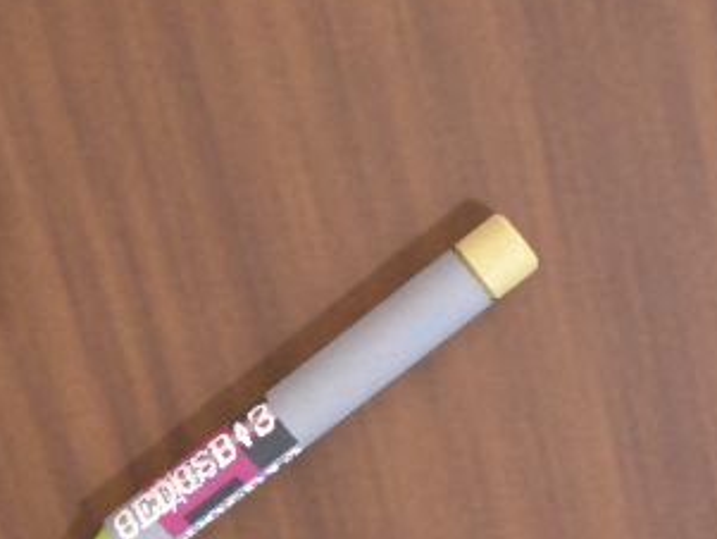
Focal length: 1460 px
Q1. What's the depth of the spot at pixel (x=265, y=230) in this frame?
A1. 9 inches

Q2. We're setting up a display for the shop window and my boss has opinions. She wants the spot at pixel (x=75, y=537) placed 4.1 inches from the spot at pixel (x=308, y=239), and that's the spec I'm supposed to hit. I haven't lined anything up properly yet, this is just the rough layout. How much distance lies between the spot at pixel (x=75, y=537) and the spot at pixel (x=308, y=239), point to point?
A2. 2.5 inches

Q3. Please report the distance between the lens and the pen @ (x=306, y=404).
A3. 8.8 inches

